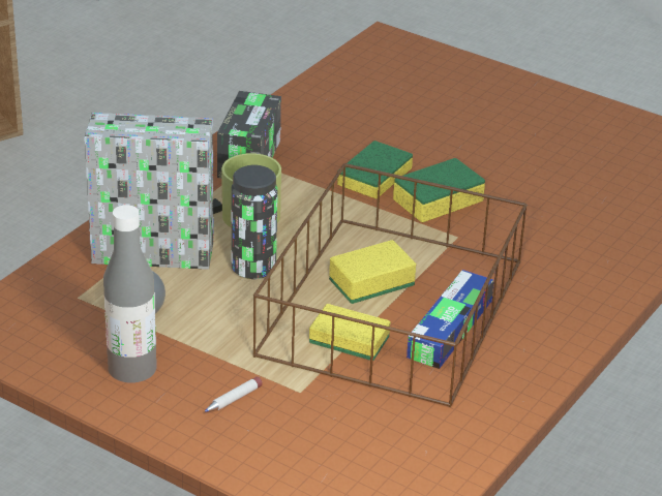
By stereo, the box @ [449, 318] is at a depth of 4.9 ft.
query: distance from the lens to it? 4.9 ft
